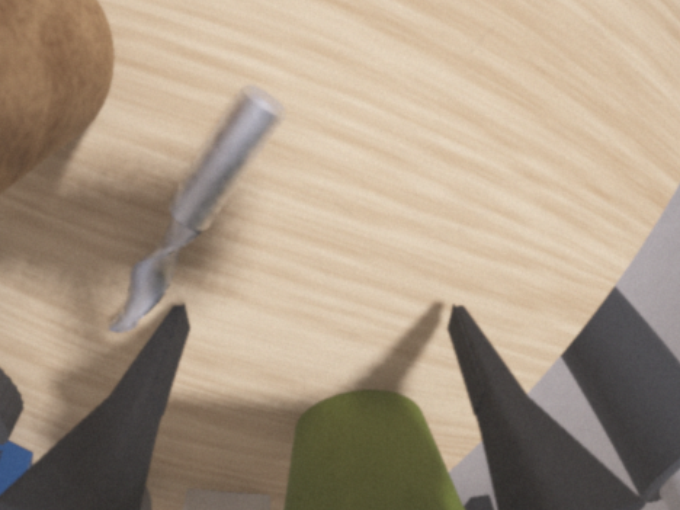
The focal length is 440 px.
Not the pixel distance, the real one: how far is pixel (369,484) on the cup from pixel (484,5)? 14cm.
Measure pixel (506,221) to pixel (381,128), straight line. 5cm.
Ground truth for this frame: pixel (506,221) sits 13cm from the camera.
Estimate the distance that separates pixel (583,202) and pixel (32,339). 20cm.
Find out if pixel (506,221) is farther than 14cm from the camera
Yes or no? No.
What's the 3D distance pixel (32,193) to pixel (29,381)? 9cm.
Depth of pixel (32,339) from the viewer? 14cm.
